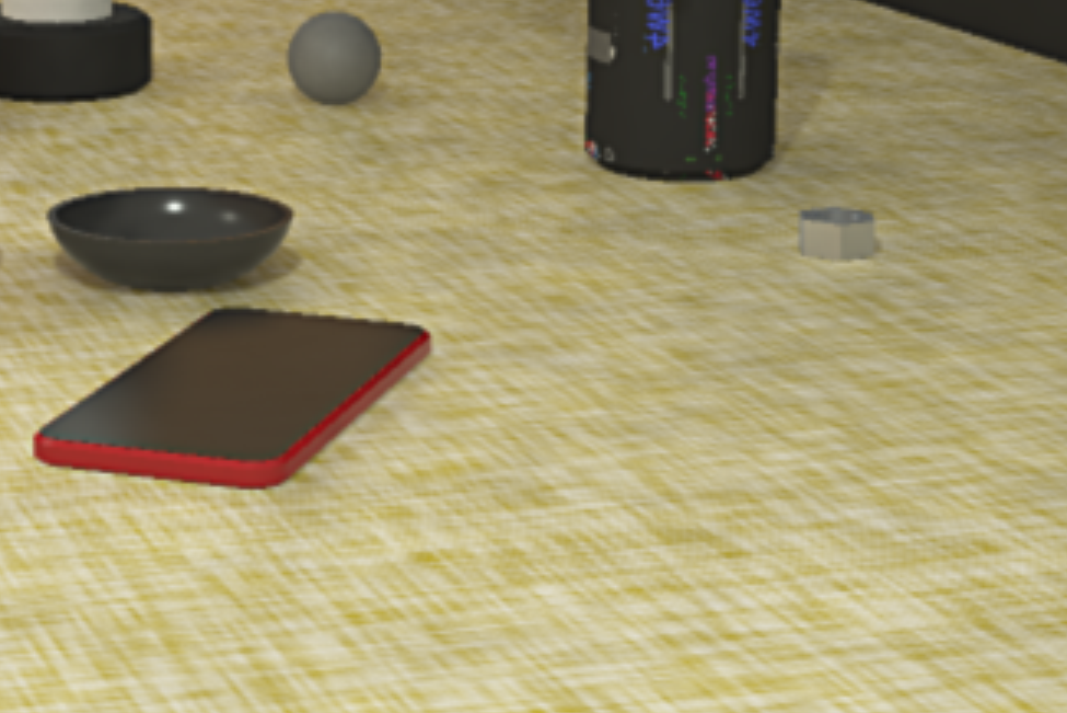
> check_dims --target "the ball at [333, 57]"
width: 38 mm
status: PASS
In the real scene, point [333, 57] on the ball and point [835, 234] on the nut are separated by 297 mm, point to point.
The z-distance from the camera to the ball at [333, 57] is 1282 mm.
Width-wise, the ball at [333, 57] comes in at 38 mm.
